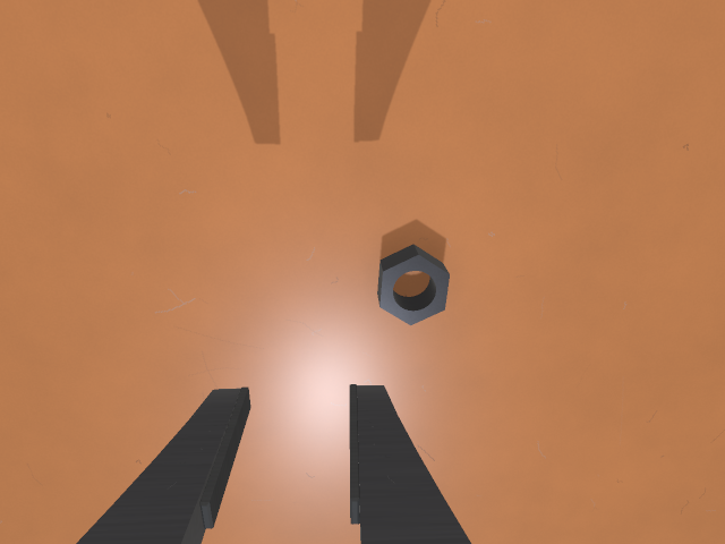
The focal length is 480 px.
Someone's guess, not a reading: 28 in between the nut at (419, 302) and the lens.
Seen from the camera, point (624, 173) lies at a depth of 7.3 in.
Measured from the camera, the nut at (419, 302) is 7.6 in away.
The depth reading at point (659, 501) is 9.7 in.
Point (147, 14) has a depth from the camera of 6.2 in.
